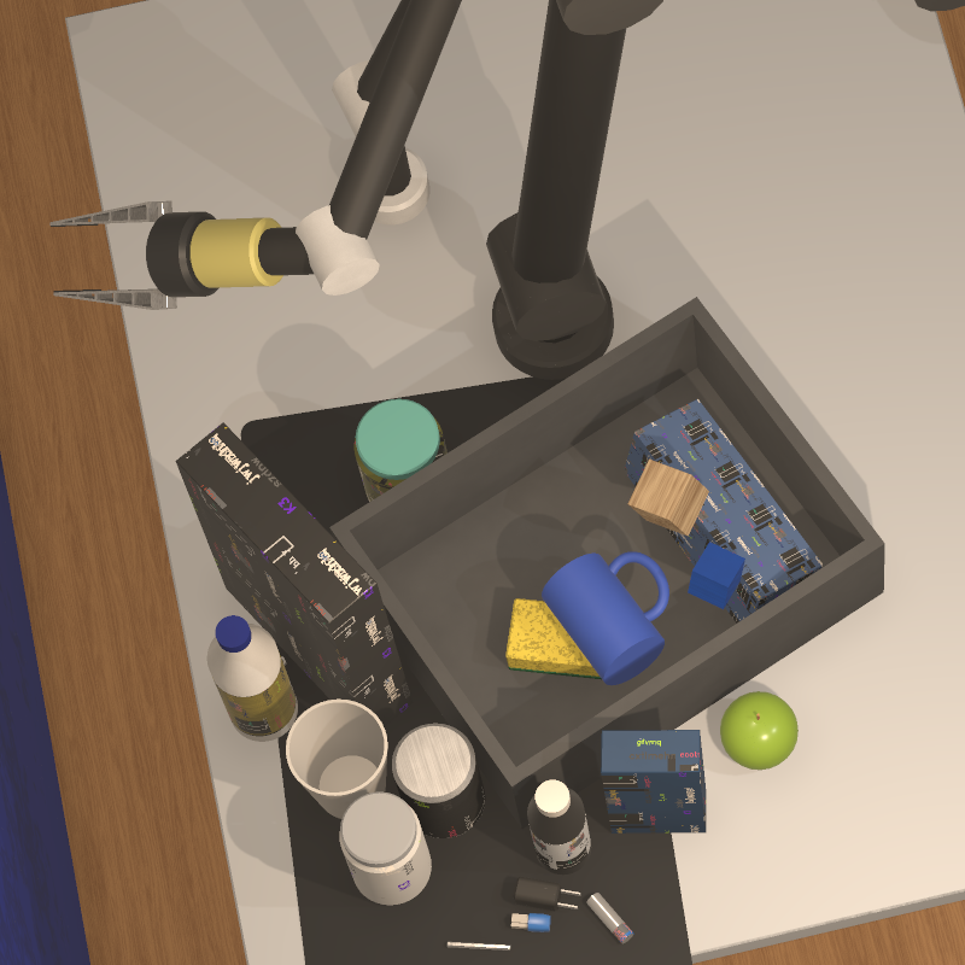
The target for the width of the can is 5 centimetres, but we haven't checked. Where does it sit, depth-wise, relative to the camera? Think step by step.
Real size ≈ 7.3 cm
Edge pixels: (398, 792), (478, 770)
Apparent size = √((478 - 398)² + (792 - 770)²) = 83 px
Focal length ≈ 3930 px
Distance from the camera = focal length × real size / apparent size = 3930 × 7.3 / 83 = 345.7 cm
